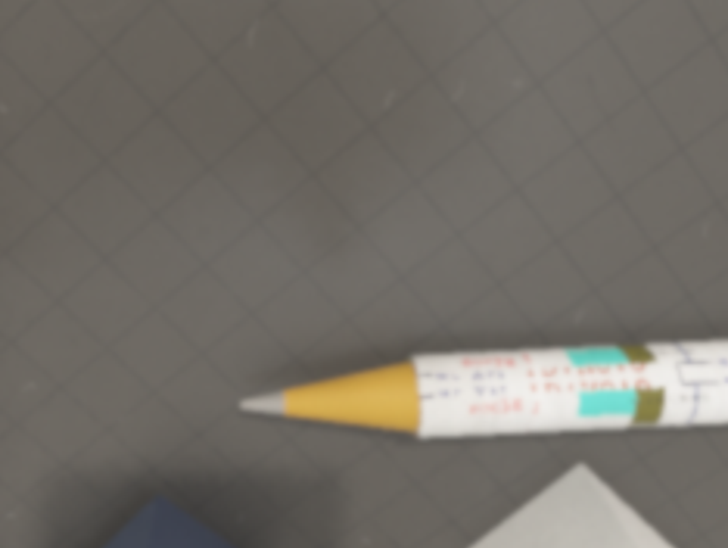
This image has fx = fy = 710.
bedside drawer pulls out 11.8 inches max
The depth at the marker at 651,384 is 5.7 inches.
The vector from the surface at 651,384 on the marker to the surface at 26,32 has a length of 5.3 inches.
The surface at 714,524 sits 7.1 inches from the camera.
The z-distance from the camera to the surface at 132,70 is 4.9 inches.
